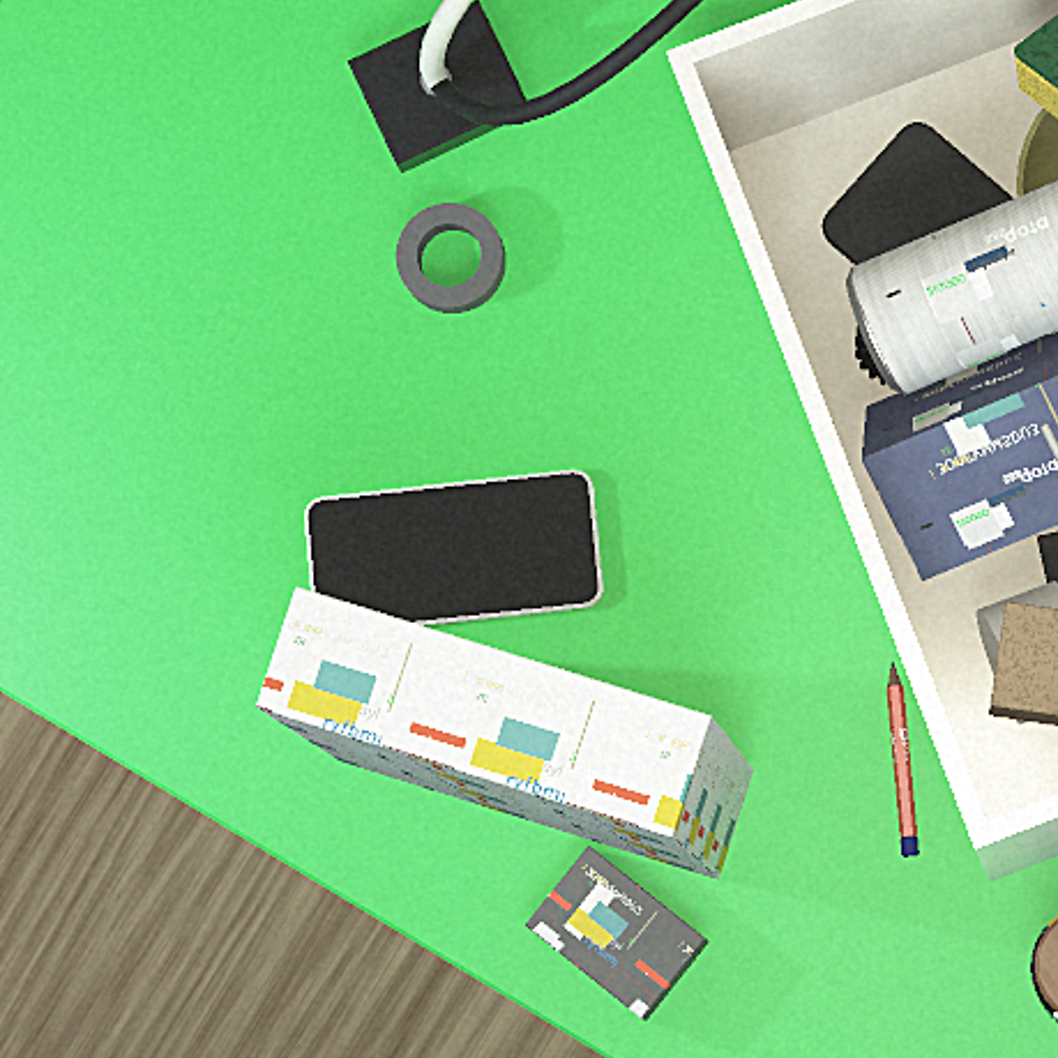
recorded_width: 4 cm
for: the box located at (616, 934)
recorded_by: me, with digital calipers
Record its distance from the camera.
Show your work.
Actual size = 4.0 cm (given)
Edge pixels: (586, 971), (649, 892)
Size in the image = sqrt((649 - 586)**2 + (971 - 892)**2) = 101 px
Focal length ~ 5880 px
Distance = focal length * actual size / size in the image = 5880 * 4.0 / 101 = 232.9 cm
